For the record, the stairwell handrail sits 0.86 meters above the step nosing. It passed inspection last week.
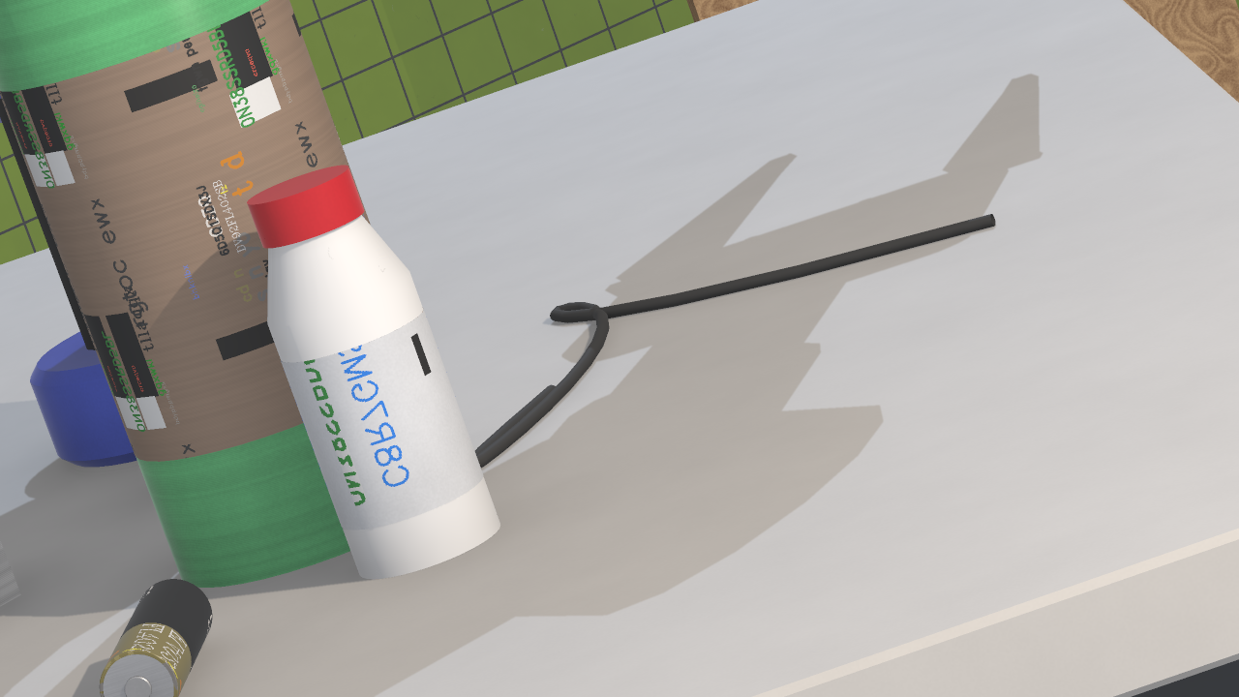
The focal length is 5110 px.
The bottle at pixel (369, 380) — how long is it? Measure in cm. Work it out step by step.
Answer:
Distance from the camera ≈ 141.8 cm
Edges: (295, 177), (435, 565)
Size in the image = √((435 − 295)² + (565 − 177)²) = 412 px
True size = distance from the camera × size in the image ÷ focal length = 141.8 × 412 ÷ 5110 = 11.4 cm
